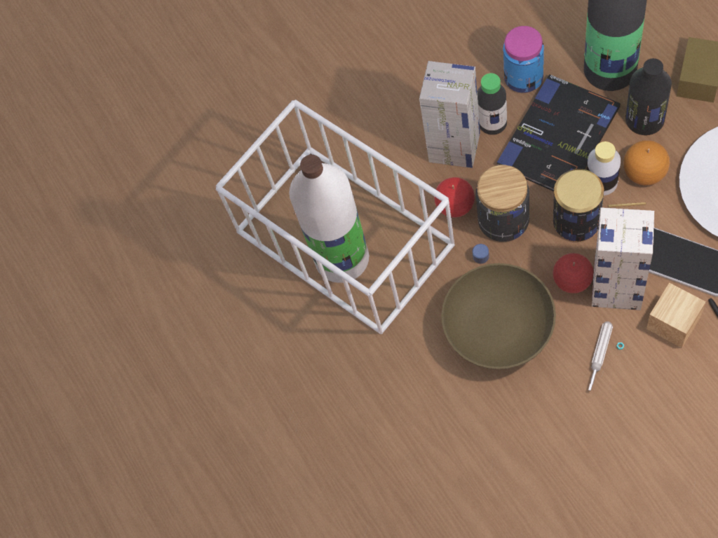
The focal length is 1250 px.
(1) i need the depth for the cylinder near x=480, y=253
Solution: Roughly 1.95m.
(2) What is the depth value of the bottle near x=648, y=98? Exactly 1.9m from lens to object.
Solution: 1.9m.
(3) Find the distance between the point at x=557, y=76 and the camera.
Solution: Roughly 2.06m.
